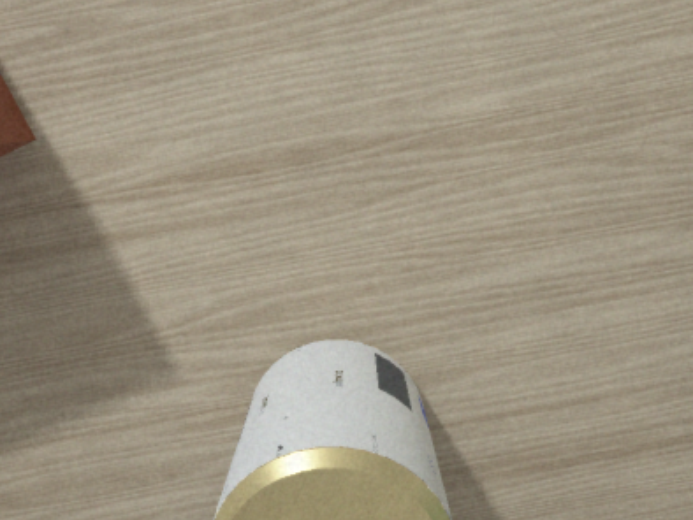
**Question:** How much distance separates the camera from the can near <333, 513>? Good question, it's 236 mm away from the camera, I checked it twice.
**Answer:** 236 mm

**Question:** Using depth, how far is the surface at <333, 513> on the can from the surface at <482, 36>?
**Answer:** 205 mm

